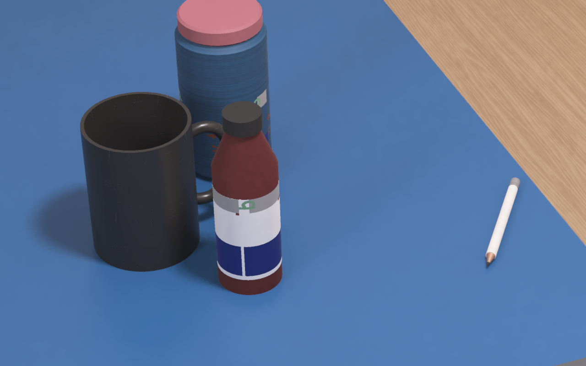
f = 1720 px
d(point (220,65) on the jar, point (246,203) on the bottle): 0.16 metres
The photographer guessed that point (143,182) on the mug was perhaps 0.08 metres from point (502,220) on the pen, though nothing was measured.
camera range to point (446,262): 1.37 metres
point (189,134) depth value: 1.33 metres
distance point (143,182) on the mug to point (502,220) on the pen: 0.3 metres
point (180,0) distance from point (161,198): 0.44 metres
